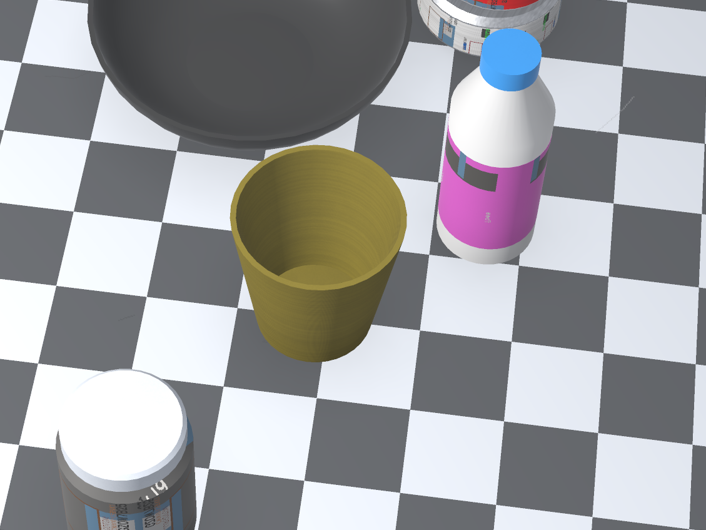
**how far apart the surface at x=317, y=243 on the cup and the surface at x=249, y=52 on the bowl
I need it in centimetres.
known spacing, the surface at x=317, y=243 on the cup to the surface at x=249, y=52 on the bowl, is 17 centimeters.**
17

